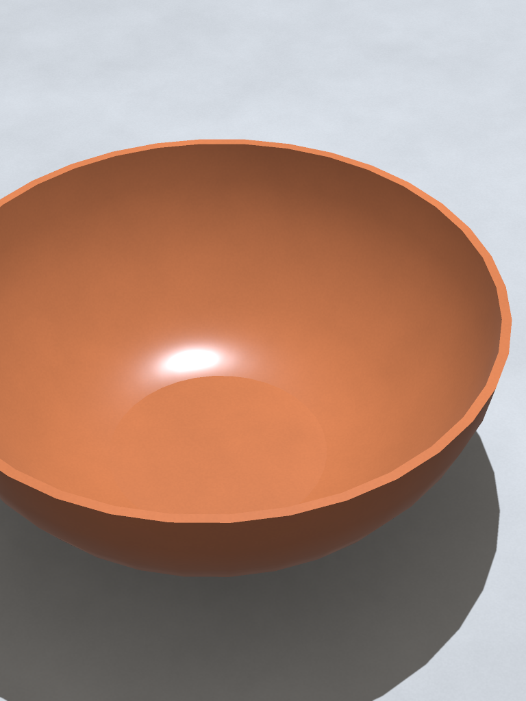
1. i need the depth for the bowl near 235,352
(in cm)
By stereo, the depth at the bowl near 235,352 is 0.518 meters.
Depth: 51.8 cm.
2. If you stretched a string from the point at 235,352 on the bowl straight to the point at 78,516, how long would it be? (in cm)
14.6 cm
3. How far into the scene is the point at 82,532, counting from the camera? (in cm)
39.1 cm.
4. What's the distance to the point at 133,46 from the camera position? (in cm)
The camera is 69.6 cm from the point at 133,46.
